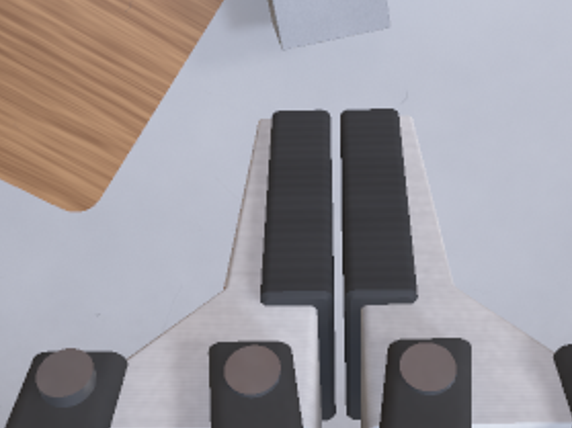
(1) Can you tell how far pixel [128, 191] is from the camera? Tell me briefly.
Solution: Relative to the camera, pixel [128, 191] sits at a depth of 34.5 centimetres.
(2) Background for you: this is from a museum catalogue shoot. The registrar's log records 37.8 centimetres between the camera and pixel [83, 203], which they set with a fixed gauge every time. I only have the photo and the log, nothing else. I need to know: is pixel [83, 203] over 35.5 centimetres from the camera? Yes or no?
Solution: Yes.
